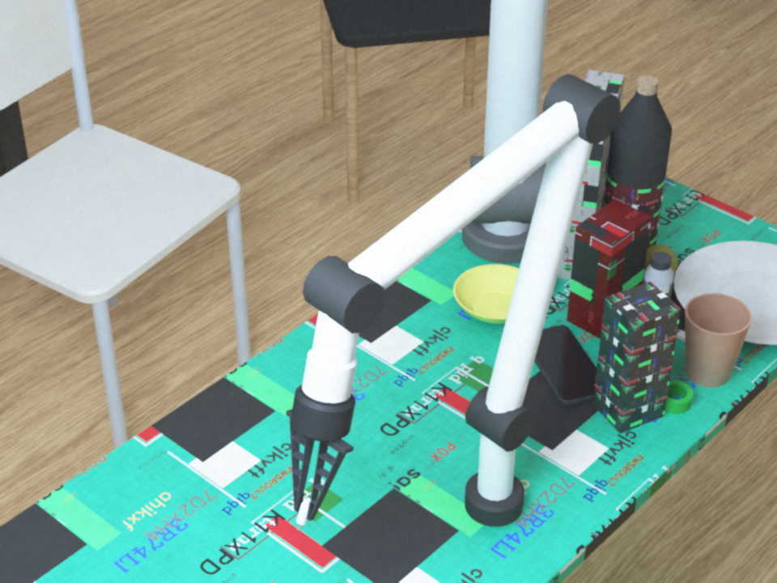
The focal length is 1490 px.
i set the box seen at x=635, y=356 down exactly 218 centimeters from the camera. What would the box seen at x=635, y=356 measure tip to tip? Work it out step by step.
Distance from the camera ≈ 218.0 cm (as stated)
Opposite edges: (627, 430), (645, 284)
Size in the image = sqrt((645 - 627)^2 + (430 - 284)^2) = 147 px
Physical size = distance from the camera * size in the image / focal length = 218.0 * 147 / 1490 = 21.5 cm
